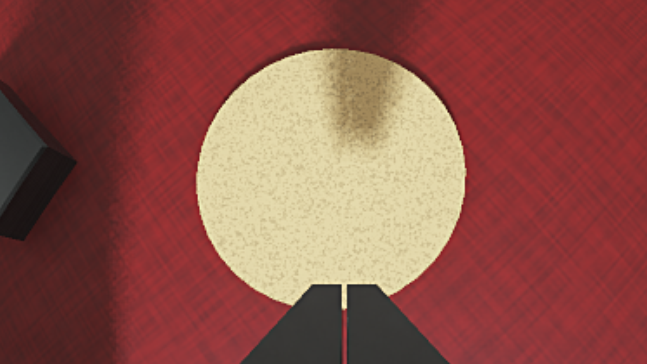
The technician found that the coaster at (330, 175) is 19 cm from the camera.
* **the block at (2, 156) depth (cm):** 18.8
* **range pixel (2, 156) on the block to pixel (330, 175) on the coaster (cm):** 15.3
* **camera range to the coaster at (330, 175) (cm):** 19
